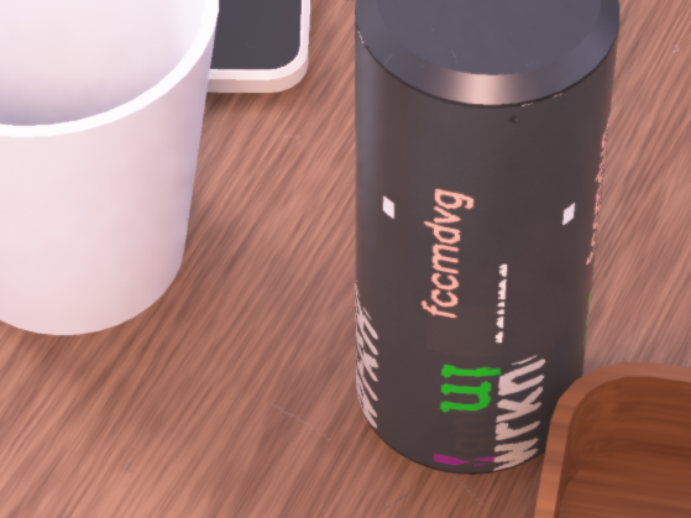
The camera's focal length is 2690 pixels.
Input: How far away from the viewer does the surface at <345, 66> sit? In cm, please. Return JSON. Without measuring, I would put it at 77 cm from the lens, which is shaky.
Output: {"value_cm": 70.6}
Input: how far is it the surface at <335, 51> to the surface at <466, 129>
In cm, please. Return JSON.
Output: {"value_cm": 18.6}
